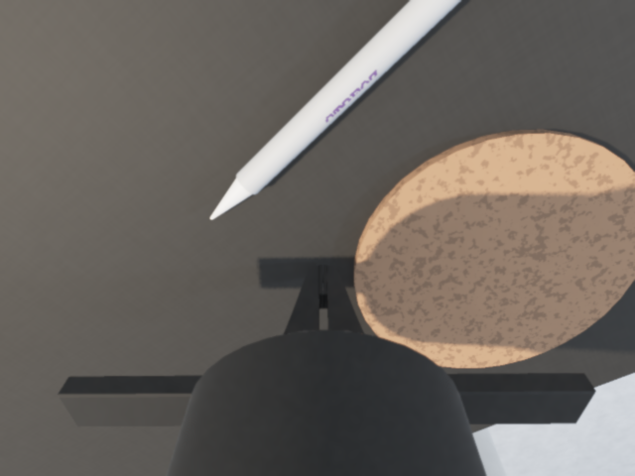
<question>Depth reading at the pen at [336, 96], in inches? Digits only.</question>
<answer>4.1</answer>
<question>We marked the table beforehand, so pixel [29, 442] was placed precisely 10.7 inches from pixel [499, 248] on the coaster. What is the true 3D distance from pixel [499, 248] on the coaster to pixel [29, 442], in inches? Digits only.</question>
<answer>10.7</answer>
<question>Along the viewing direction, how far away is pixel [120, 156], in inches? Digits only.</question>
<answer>5.2</answer>
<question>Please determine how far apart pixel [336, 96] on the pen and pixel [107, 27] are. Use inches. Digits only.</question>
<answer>2.7</answer>
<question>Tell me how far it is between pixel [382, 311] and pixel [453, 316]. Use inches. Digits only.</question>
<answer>1.2</answer>
